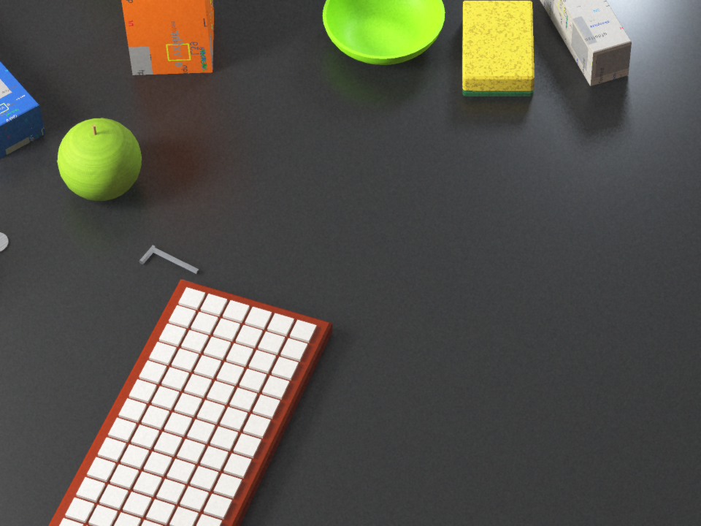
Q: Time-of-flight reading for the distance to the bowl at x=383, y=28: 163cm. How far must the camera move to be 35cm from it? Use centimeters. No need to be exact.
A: 128cm
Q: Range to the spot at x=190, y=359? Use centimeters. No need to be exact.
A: 144cm
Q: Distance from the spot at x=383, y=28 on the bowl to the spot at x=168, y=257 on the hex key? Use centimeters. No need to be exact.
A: 25cm
